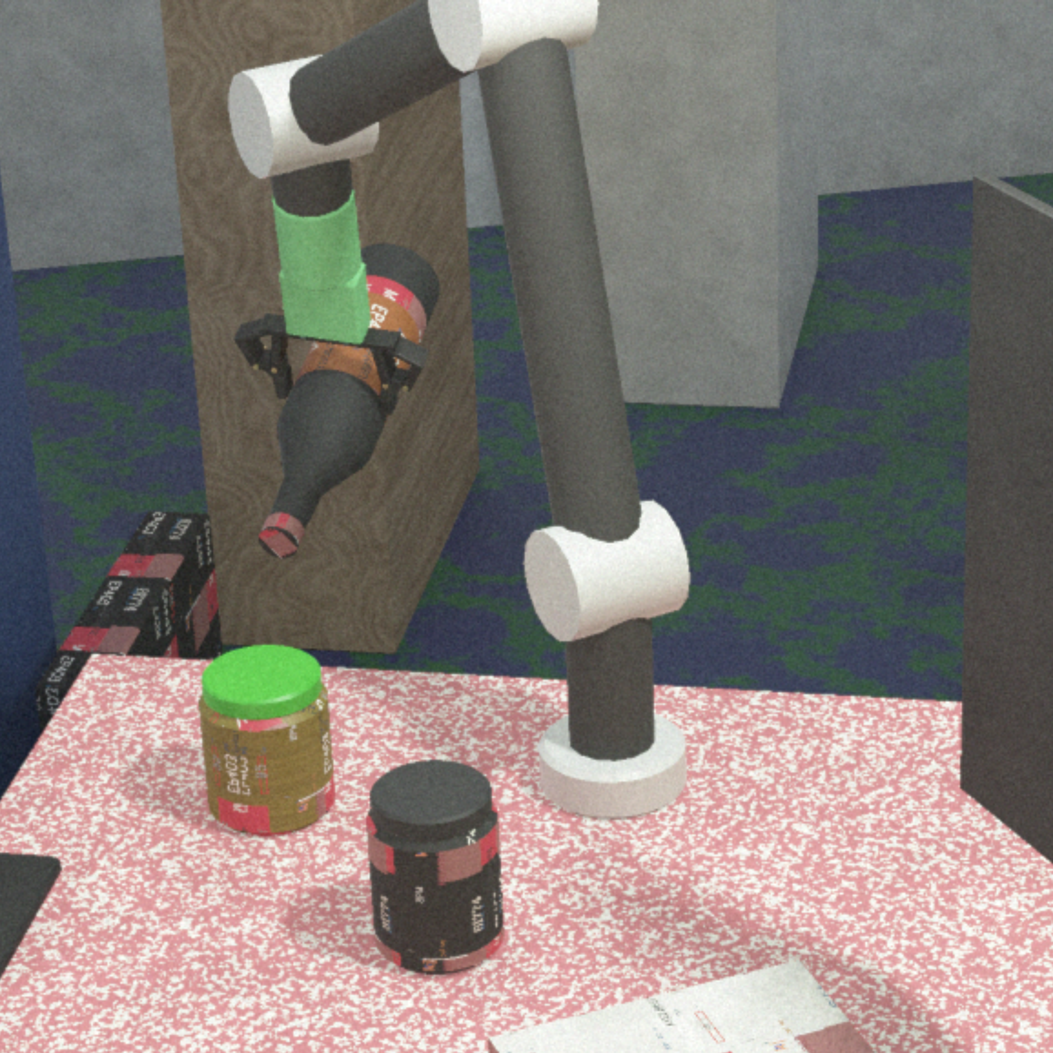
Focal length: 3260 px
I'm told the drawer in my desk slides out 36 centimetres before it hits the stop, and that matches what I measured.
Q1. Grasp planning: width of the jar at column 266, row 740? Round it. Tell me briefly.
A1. The jar at column 266, row 740 has a width of 9 centimetres.

